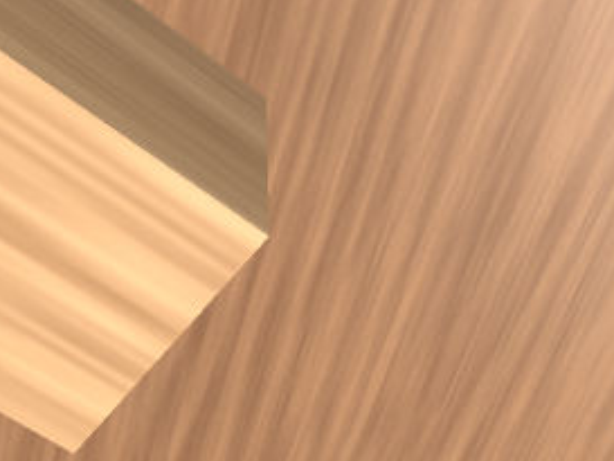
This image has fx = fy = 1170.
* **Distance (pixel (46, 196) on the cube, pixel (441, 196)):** 6.3 centimeters
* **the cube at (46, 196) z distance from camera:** 12 centimeters
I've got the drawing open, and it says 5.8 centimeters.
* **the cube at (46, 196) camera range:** 5.8 centimeters
